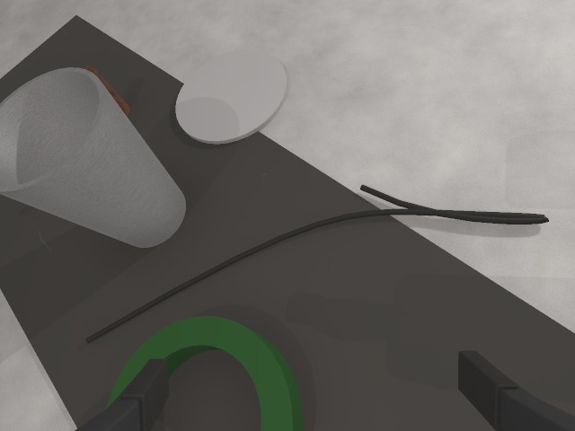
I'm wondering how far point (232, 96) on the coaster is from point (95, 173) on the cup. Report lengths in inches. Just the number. 6.3
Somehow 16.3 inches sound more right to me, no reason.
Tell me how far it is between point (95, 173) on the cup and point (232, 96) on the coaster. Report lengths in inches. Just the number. 6.3
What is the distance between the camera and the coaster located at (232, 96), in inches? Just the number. 12.6
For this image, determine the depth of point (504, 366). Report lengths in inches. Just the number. 7.5
